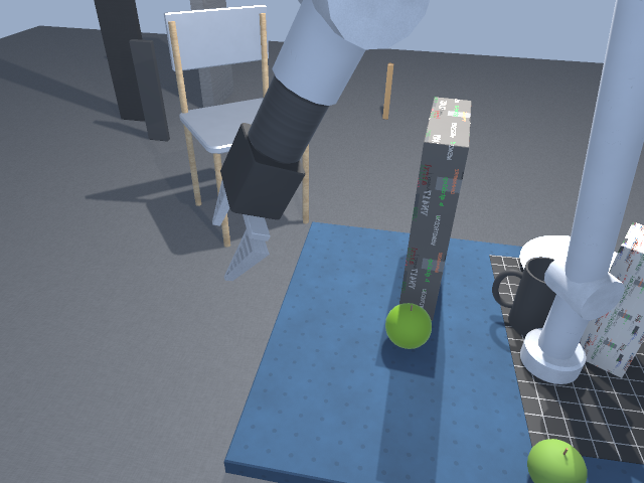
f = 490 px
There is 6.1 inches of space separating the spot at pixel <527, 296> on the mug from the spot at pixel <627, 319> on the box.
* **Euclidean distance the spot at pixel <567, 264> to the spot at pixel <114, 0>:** 140.9 inches
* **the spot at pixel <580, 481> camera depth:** 25.1 inches
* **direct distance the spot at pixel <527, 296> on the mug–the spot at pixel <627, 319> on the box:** 6.1 inches
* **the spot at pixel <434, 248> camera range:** 33.5 inches
